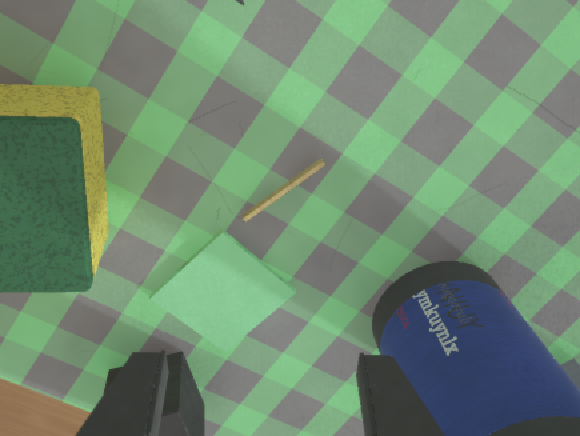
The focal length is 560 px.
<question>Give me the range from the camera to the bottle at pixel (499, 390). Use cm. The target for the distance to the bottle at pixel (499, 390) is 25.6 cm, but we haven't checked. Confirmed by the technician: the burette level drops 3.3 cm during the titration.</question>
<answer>about 19.5 cm</answer>
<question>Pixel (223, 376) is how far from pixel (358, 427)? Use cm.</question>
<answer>about 8 cm</answer>
